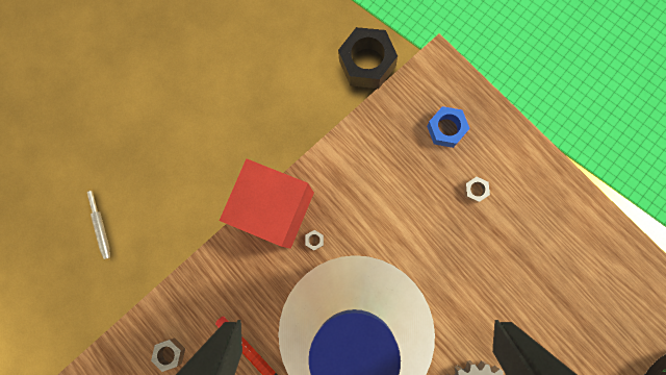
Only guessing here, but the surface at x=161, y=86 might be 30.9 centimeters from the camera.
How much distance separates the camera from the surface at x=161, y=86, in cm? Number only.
39.3
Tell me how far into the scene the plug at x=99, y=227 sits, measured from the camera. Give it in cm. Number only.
37.2
